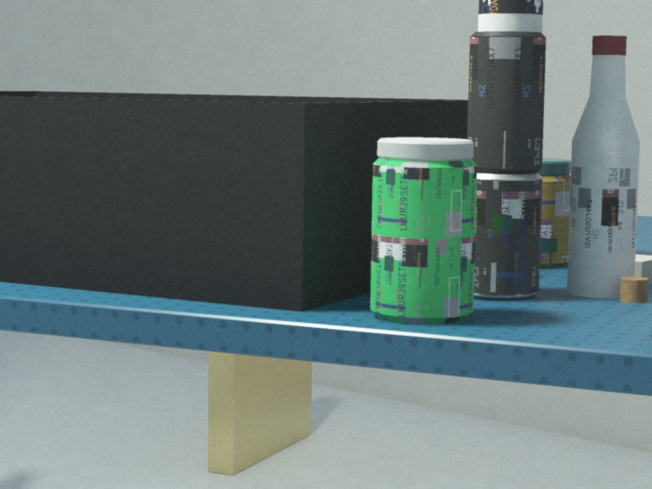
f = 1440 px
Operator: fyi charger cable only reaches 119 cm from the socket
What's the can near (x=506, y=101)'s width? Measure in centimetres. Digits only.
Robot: 6.5
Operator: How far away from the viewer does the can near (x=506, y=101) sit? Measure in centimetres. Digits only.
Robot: 122.7
